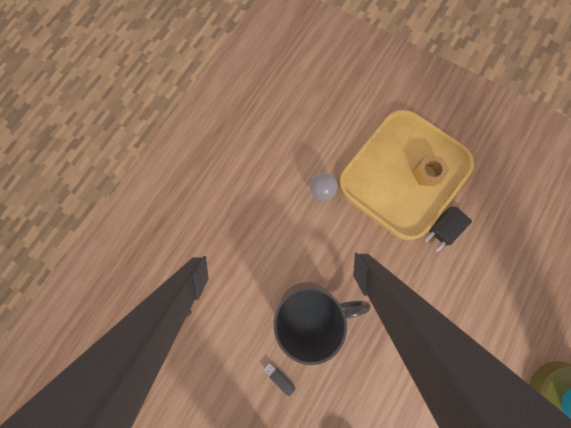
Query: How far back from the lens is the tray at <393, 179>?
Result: It's roughly 15.5 in from the lens.
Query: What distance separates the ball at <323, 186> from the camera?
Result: It's roughly 14.1 in from the lens.
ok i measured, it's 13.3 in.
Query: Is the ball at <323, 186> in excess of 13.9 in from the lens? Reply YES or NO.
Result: NO.
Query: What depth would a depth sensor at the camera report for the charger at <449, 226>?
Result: 13.4 in from the camera.
